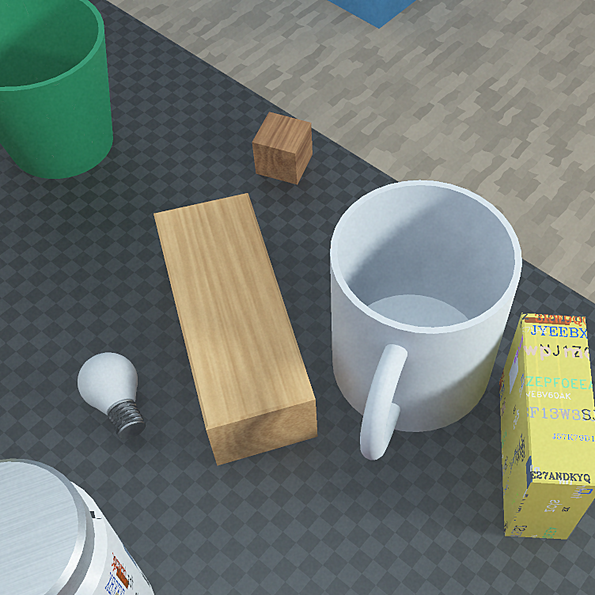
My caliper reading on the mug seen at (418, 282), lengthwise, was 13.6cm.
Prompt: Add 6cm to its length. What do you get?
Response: 19.6cm

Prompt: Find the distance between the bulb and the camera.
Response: ~44.3cm

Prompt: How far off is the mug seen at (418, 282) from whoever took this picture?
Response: ~50.3cm

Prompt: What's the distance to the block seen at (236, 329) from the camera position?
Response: ~44.4cm

